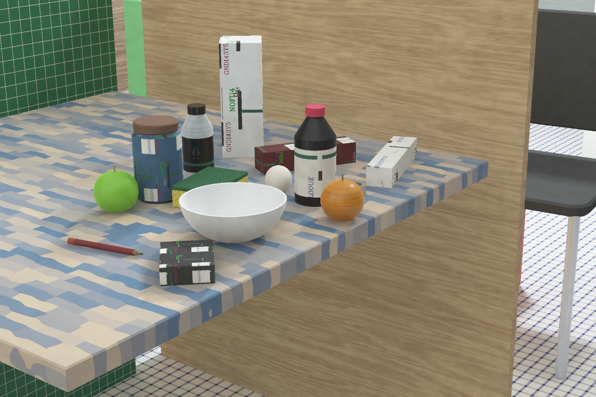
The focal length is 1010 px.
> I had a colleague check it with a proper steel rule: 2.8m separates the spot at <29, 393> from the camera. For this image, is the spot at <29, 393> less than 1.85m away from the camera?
no
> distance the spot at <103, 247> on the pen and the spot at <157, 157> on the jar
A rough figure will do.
0.26m
